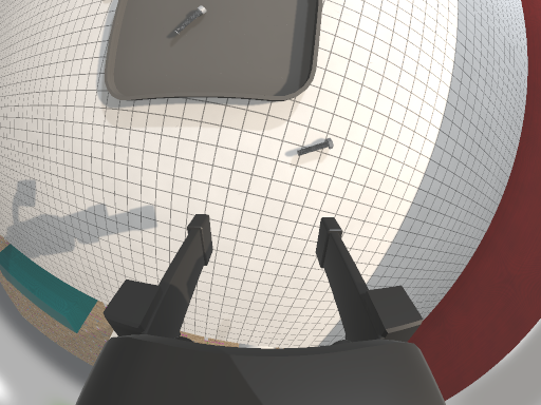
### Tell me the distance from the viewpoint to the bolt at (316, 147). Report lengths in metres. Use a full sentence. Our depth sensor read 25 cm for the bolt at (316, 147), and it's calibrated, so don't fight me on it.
Along the camera's viewing axis, the bolt at (316, 147) is 0.25 m out.

